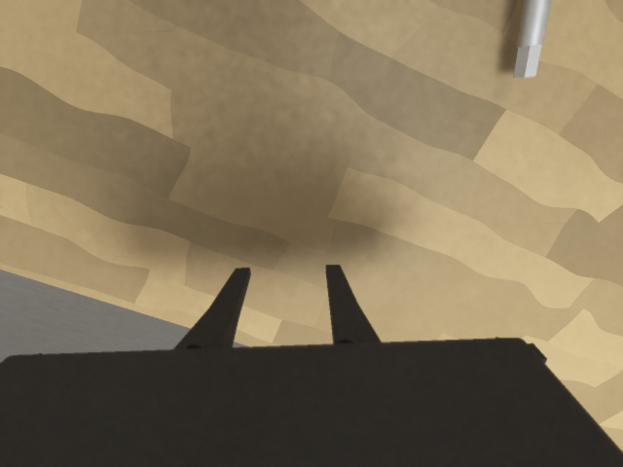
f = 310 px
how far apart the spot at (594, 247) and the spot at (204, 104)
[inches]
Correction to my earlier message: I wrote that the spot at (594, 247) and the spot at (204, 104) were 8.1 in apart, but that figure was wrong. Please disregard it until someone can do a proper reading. 7.7
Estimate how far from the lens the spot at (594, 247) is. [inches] 6.1
